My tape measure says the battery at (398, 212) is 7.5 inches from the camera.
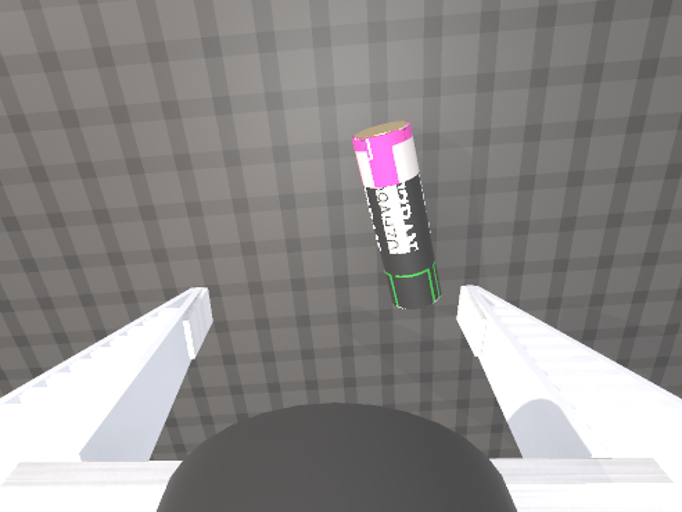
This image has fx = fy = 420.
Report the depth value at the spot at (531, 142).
About 8.1 inches

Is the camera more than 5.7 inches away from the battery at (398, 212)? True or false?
True

